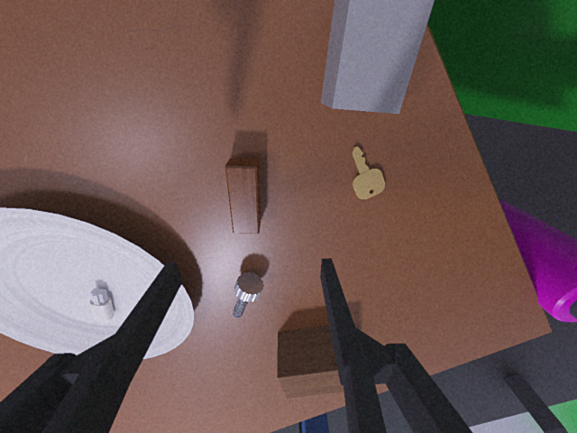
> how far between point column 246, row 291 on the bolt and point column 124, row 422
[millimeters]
Approximately 517 millimeters
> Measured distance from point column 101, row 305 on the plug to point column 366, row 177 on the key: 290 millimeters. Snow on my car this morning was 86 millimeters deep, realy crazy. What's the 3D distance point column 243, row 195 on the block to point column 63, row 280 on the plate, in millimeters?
Approximately 221 millimeters
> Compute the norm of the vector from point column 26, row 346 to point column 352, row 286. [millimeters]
Approximately 431 millimeters
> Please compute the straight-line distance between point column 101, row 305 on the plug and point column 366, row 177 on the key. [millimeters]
290 millimeters
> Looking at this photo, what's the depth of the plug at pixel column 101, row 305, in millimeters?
Approximately 225 millimeters
